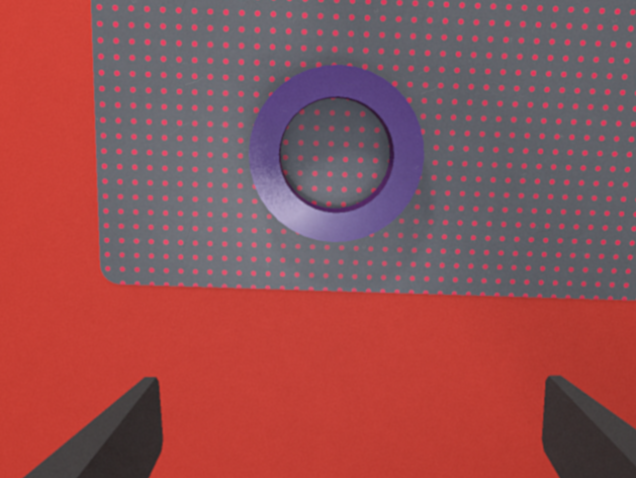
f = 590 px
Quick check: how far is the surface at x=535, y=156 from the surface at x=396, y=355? 17.5 cm
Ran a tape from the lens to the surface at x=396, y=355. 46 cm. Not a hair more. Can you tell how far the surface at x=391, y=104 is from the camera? 39.8 cm
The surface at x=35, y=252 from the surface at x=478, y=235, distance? 33.3 cm
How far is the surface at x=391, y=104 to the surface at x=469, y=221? 10.8 cm
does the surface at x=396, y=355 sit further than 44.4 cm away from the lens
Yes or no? yes
